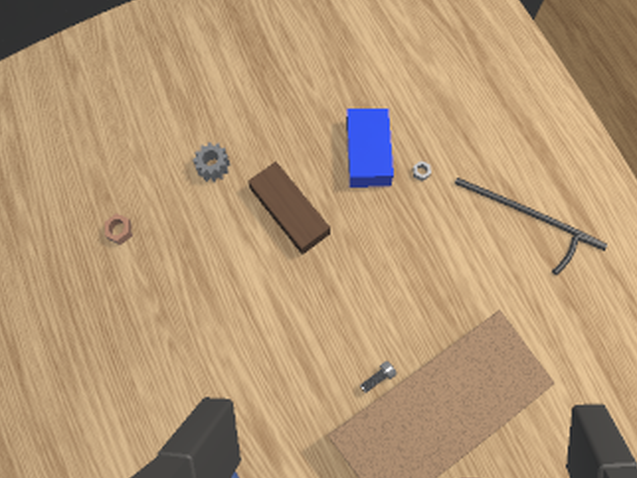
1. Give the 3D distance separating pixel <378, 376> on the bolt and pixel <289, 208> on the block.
0.136 metres
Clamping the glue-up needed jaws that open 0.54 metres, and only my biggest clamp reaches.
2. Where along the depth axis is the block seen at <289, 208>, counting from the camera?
0.446 metres
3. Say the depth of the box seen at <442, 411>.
0.384 metres
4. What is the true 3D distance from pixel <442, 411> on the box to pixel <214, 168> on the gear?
0.241 metres
